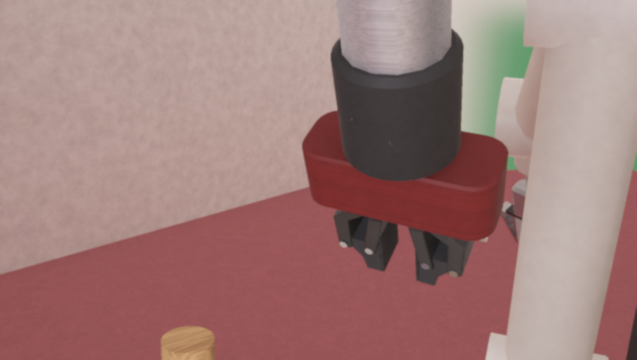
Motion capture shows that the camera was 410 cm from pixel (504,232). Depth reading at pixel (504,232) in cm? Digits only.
410
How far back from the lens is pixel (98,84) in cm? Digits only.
338.9
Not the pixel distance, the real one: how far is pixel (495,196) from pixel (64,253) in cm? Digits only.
350.8
